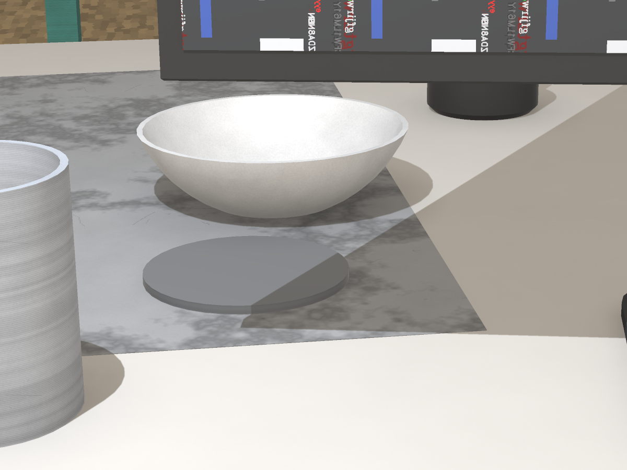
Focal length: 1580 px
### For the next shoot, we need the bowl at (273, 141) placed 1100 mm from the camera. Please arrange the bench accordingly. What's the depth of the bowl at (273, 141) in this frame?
Around 883 mm.

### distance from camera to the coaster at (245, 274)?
Around 715 mm.

